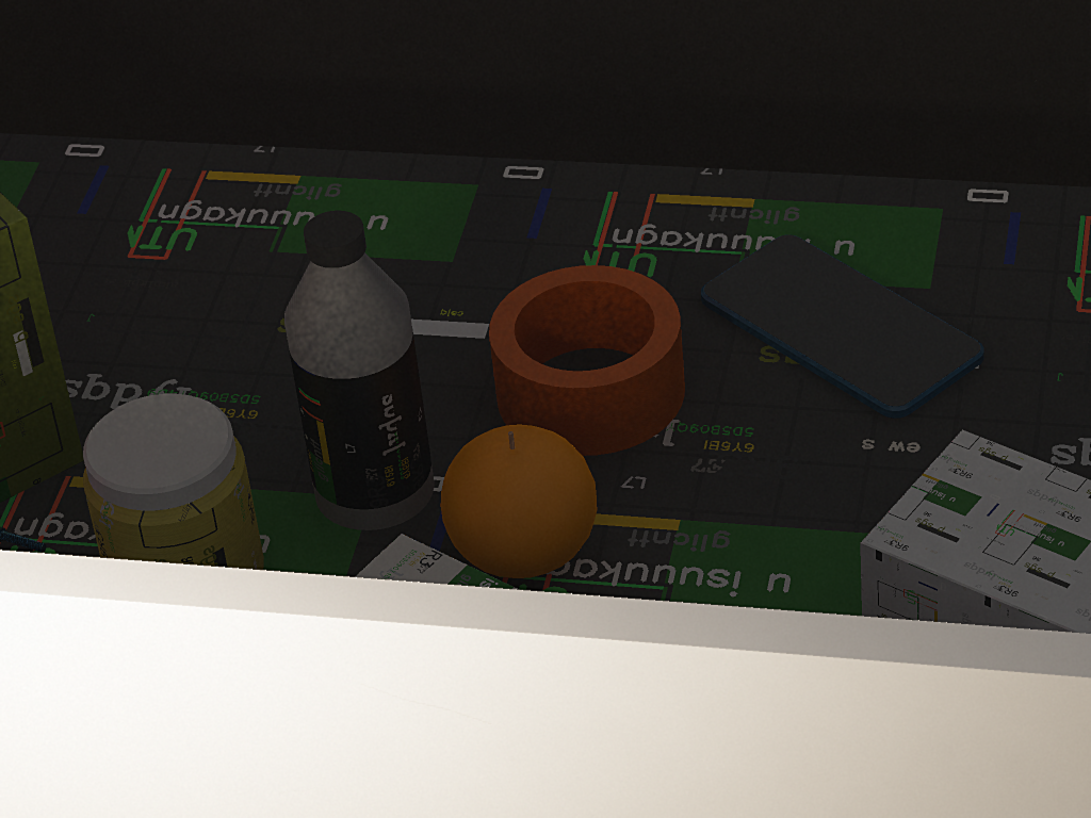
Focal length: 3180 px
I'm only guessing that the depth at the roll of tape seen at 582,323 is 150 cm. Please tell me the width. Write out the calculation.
Distance ≈ 169.9 cm
Opposite edges: (493, 369), (682, 352)
Apparent size = sqrt((682 - 493)^2 + (369 - 352)^2) = 190 px
Physical size = distance * apparent size / focal length = 169.9 * 190 / 3180 = 10.2 cm
